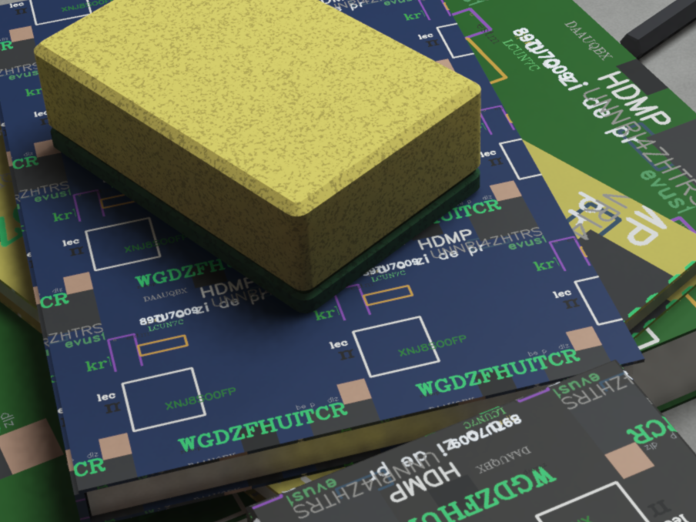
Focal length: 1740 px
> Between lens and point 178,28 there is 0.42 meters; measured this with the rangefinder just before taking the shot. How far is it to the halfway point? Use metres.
0.21 meters
